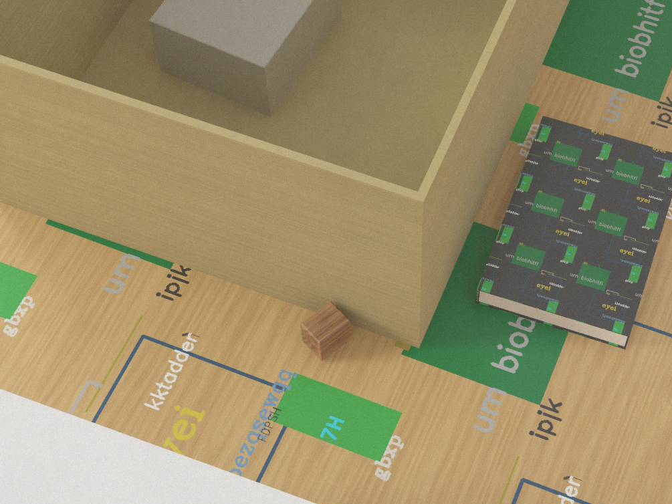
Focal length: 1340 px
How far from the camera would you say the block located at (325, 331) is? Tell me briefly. Looks like 108 cm.
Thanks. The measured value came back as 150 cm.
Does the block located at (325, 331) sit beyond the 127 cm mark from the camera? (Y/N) Y
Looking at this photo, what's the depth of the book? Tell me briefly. Depth: 159 cm.
